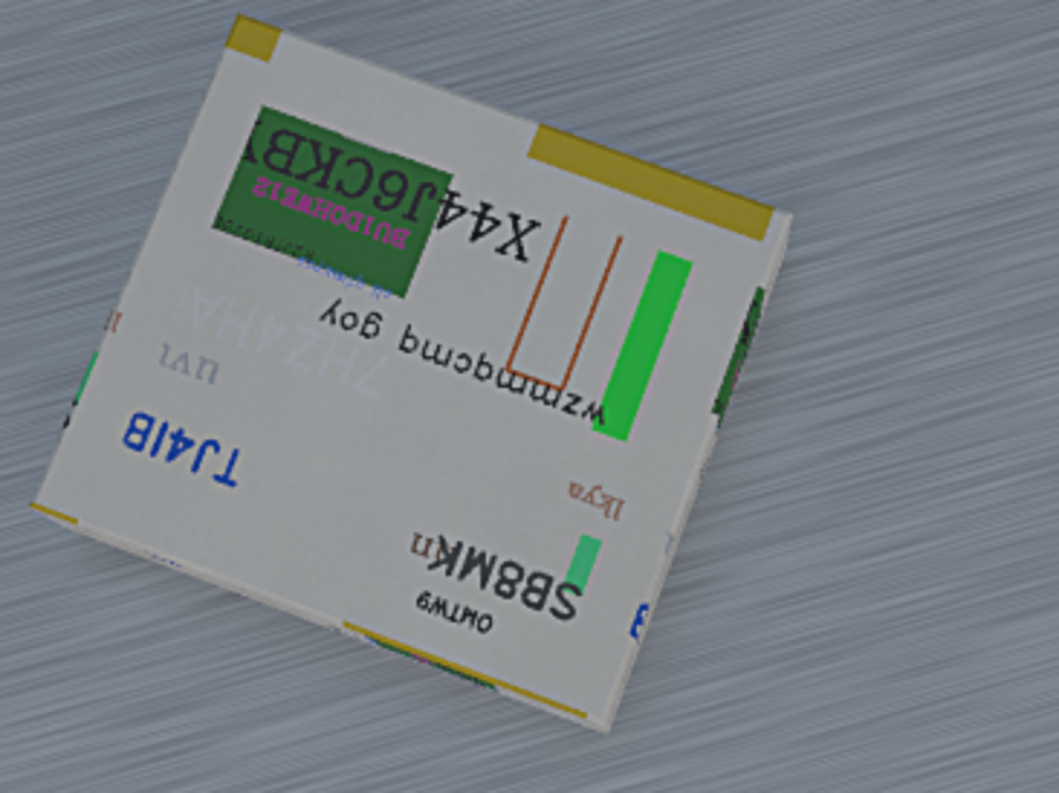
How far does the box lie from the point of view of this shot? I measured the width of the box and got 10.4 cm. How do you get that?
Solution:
Real size ≈ 10.4 cm (your figure)
Opposite edges: (133, 261), (702, 475)
Size in pixels = √((702 − 133)² + (475 − 261)²) = 608 px
Focal length ≈ 2990 px
Depth = focal length × real size ÷ size in pixels = 2990 × 10.4 ÷ 608 = 51.1 cm
